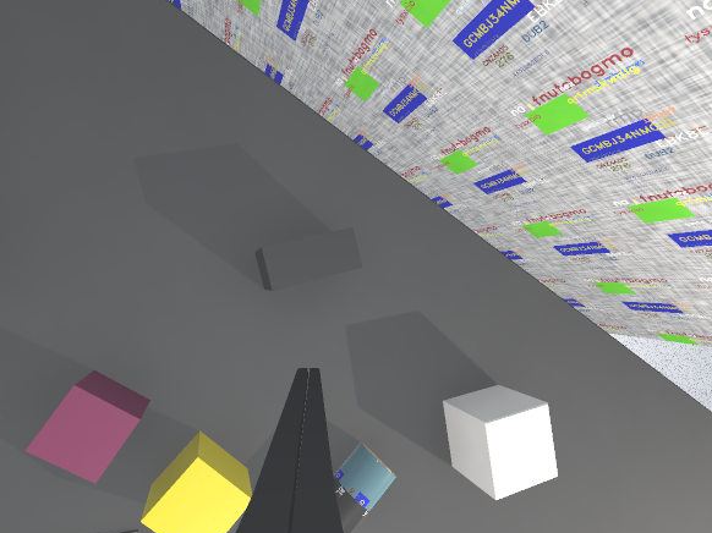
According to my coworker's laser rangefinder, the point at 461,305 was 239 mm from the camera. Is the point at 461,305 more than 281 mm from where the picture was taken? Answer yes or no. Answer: No
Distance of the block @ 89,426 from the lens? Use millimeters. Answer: 150
